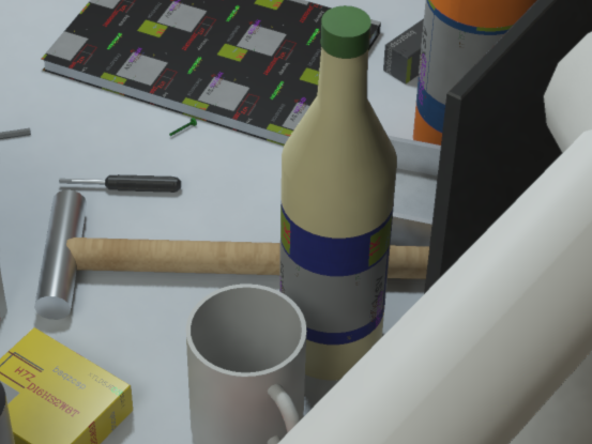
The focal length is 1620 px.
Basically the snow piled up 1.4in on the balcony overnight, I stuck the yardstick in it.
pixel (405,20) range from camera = 57.4in
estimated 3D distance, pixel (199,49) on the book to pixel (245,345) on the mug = 14in
